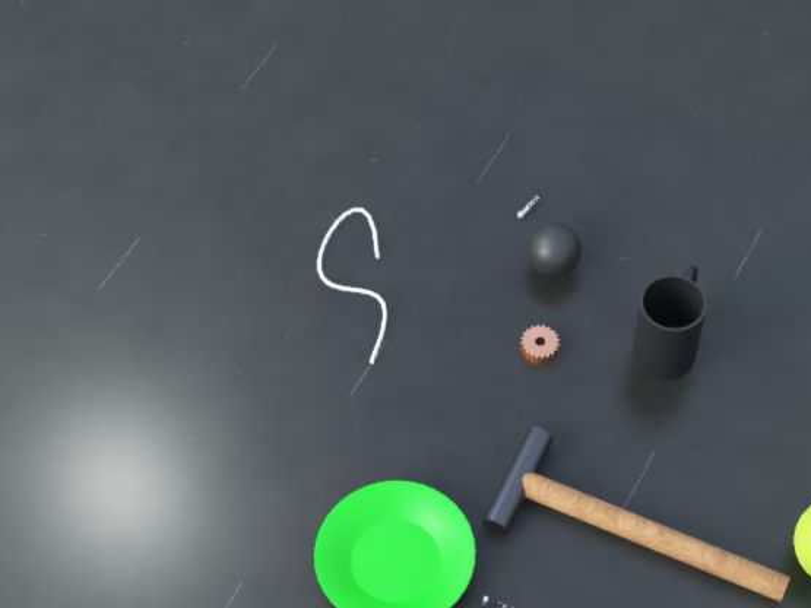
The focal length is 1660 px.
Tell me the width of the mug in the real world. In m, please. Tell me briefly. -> The width across the mug works out to 0.06 m.
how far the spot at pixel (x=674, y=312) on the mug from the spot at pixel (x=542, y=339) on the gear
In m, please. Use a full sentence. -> Between the spot at pixel (x=674, y=312) on the mug and the spot at pixel (x=542, y=339) on the gear, the distance is 0.14 m.
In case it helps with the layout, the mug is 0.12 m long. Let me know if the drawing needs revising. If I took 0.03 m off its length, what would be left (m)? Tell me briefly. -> Going by the figure you gave, it's 0.09 m.
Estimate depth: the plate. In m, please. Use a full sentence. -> The range from the camera to the plate is 1.73 m.
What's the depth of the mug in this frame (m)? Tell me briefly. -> The depth of the mug is 1.85 m.
